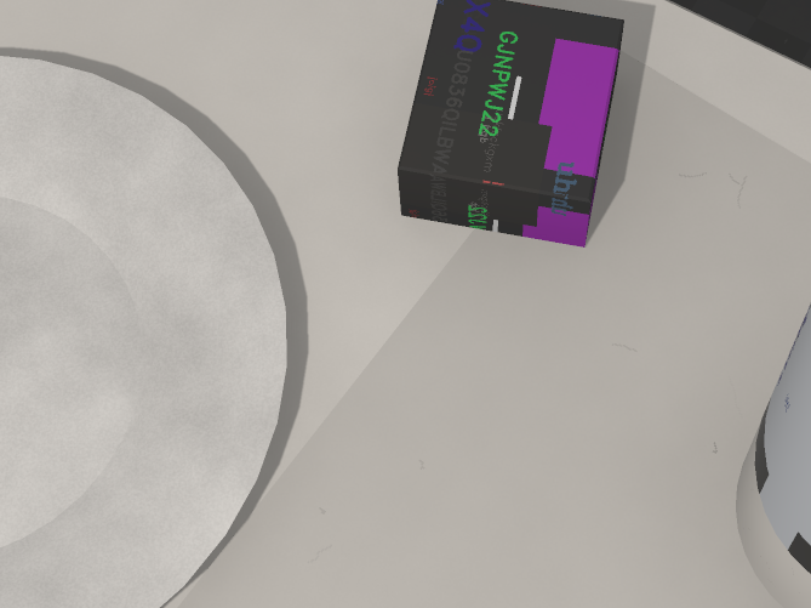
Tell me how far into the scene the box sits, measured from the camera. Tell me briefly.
Along the camera's viewing axis, the box is 0.535 metres out.
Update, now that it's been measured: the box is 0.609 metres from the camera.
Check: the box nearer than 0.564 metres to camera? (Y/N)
N.
